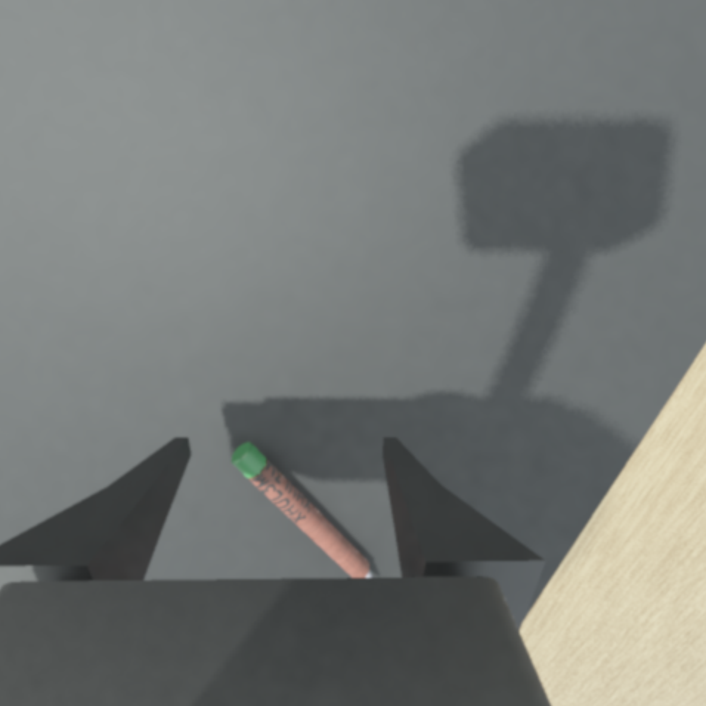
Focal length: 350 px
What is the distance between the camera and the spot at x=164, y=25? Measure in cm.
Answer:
10.4
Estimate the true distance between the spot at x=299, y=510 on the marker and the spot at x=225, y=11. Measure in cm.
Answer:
21.4
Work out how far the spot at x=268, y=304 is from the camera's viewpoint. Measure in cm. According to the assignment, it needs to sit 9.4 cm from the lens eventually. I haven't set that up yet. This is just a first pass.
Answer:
15.1
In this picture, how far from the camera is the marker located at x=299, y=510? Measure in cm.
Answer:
19.6
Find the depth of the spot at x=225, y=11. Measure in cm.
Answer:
10.4
